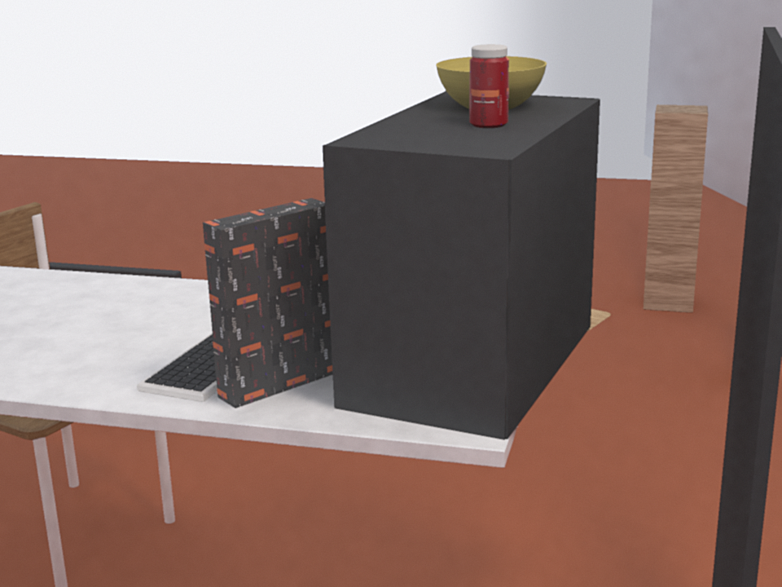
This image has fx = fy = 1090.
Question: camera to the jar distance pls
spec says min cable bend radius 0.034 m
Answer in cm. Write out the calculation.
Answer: Real size ≈ 5.9 cm
Edges: (469, 86), (507, 86)
Apparent size = 507 - 469 = 38 px
Depth = focal length × real size / apparent size = 1090 × 5.9 / 38 = 169.2 cm
